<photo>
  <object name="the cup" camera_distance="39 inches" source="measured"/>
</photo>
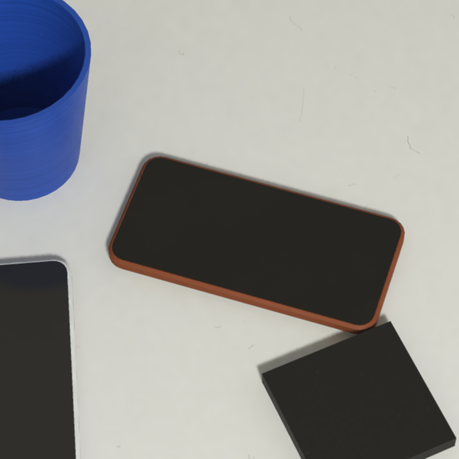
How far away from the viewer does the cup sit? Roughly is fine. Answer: 39 inches
